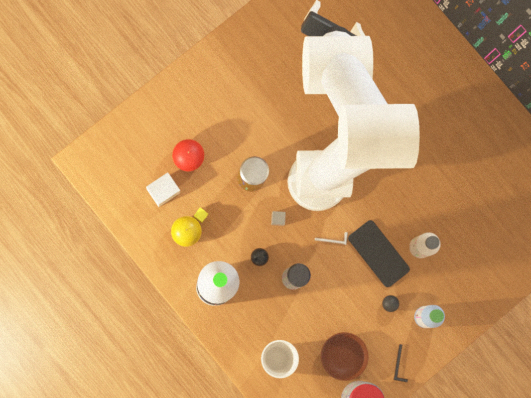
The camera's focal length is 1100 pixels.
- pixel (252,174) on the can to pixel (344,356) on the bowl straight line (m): 0.48
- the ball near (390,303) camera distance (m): 2.55
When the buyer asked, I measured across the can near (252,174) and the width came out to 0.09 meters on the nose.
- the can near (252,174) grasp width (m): 0.09
